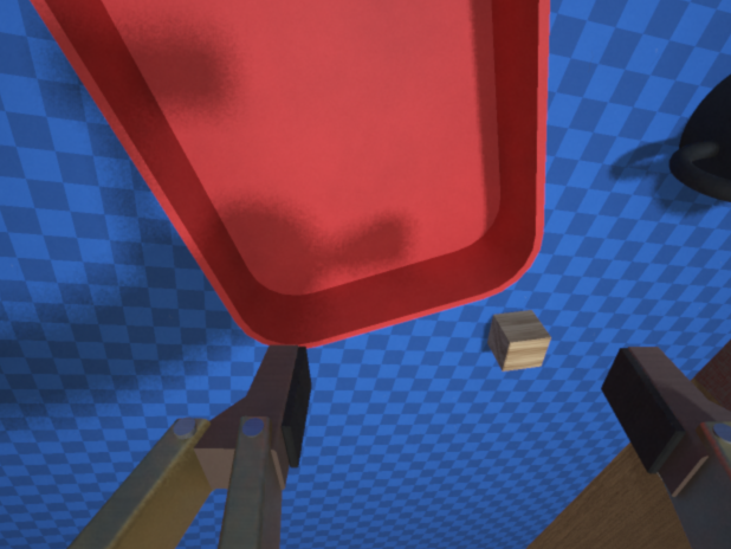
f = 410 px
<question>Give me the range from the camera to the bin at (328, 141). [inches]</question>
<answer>8.8 inches.</answer>
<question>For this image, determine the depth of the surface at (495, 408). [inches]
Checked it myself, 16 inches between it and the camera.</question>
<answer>16 inches.</answer>
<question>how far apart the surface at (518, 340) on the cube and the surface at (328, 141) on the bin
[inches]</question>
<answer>7.7 inches.</answer>
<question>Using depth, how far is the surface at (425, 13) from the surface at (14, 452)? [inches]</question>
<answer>17.6 inches.</answer>
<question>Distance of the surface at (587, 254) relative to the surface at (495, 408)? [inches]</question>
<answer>7.2 inches.</answer>
